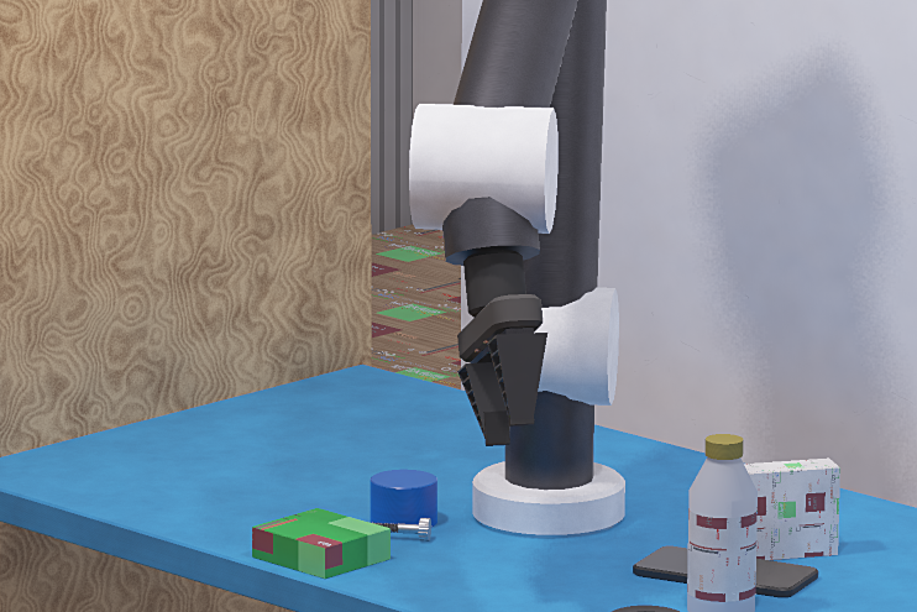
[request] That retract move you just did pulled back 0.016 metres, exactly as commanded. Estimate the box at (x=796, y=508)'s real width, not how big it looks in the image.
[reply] about 0.07 metres
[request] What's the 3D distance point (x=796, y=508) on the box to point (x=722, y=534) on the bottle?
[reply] about 0.18 metres
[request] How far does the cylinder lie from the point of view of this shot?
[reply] about 4.1 metres
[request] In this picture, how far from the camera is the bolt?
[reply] about 4.09 metres
